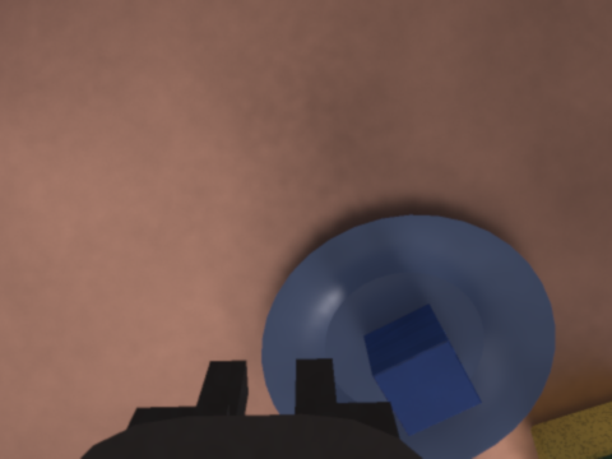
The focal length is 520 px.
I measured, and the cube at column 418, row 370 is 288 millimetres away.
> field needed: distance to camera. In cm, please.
28.8
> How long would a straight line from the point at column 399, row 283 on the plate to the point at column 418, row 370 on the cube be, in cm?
5.6
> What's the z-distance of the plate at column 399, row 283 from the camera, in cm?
32.3
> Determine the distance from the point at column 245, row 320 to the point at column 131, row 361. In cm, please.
8.1
